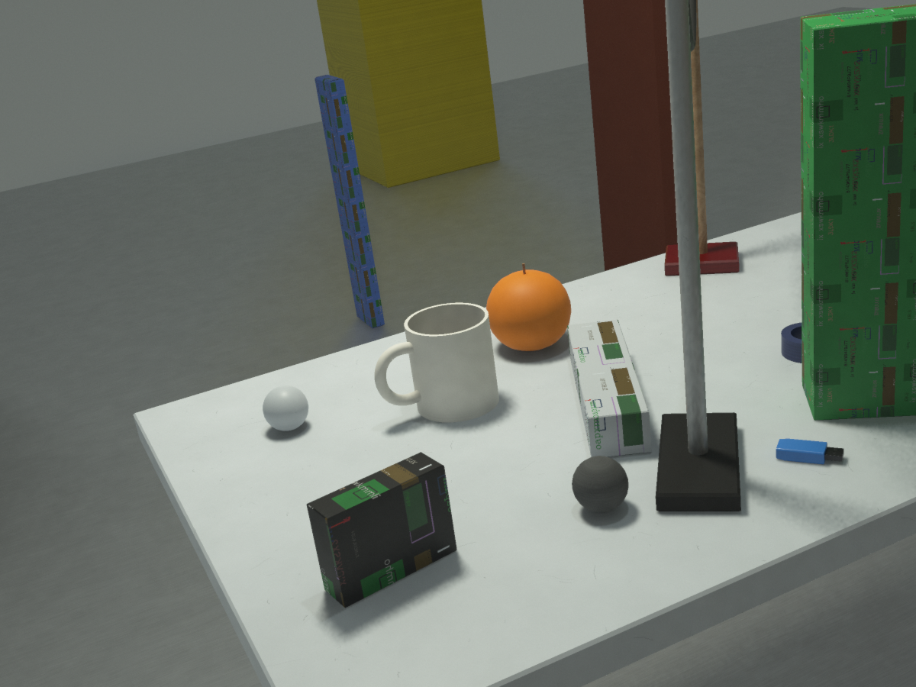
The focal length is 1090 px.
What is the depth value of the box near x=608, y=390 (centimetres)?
87.1 cm

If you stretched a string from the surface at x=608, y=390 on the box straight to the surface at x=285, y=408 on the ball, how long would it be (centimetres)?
27.6 cm

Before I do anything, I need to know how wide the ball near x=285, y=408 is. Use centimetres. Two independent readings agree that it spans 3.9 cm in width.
3.9 cm

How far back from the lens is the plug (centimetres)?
81 cm

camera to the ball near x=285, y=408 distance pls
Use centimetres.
95.1 cm

